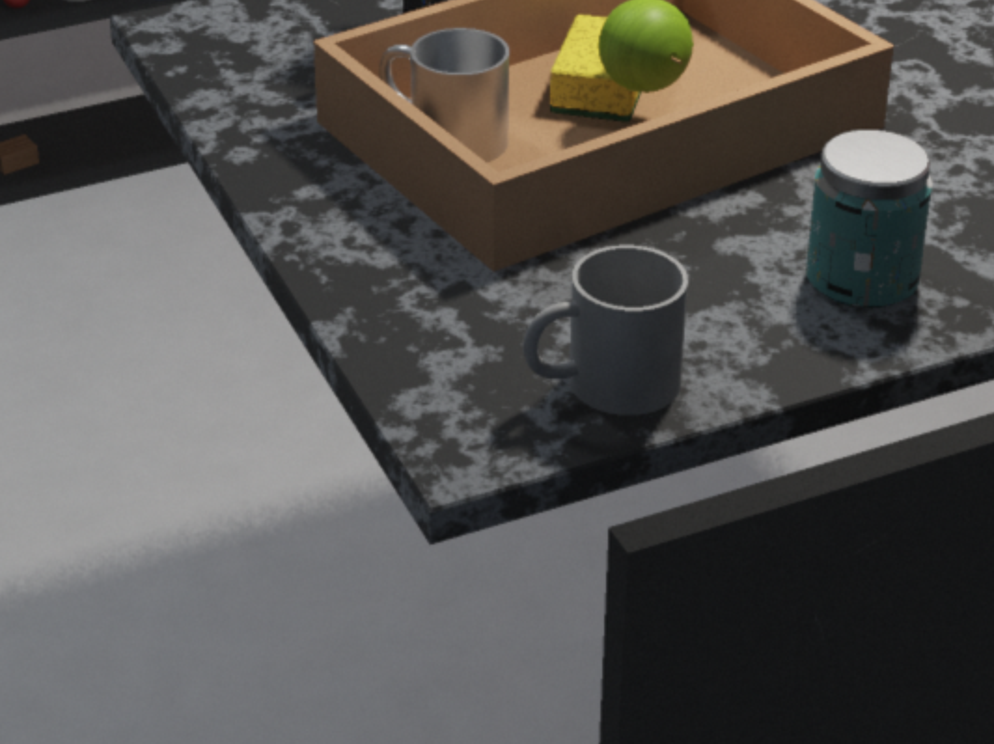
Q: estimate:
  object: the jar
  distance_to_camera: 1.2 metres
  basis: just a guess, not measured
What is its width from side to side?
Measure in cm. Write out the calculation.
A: Distance from the camera ≈ 145.8 cm
Endpoints: (812, 212), (925, 226)
Size in pixels = √((925 − 812)² + (226 − 212)²) = 114 px
Focal length ≈ 2100 px
Real size = distance from the camera × size in pixels / focal length = 145.8 × 114 / 2100 = 7.9 cm
